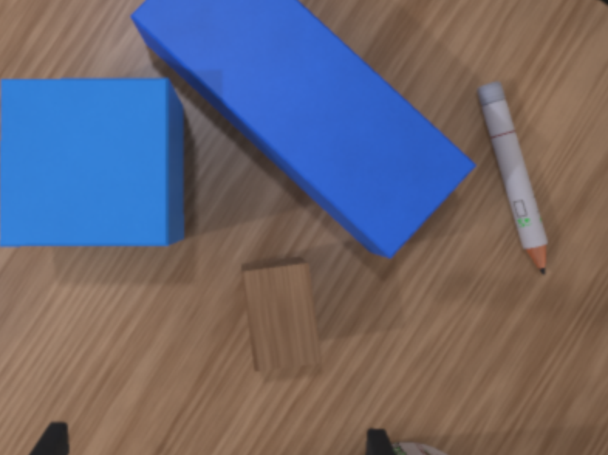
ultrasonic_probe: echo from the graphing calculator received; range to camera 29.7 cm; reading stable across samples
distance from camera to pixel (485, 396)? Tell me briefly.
Pixel (485, 396) sits about 30.3 cm away.
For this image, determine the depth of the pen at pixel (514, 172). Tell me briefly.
Looks like 29.2 cm.
